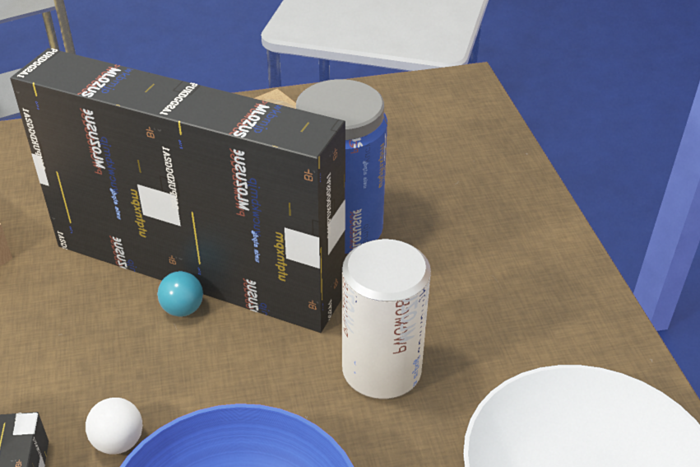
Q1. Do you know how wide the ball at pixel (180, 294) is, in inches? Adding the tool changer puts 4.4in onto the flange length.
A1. About 1.5in.

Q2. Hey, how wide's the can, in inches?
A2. Close to 2.5in.

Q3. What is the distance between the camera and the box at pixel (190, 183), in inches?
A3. Roughly 29.2in.

